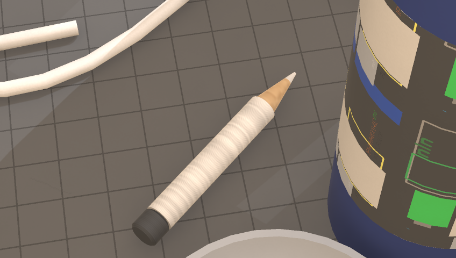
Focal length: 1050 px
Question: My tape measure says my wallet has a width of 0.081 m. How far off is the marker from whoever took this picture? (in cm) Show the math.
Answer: True size ≈ 1.2 cm
Edges: (207, 145), (228, 165)
Size in the image = √((228 − 207)² + (165 − 145)²) = 29 px
Depth = focal length × true size ÷ size in the image = 1050 × 1.2 ÷ 29 = 43.4 cm
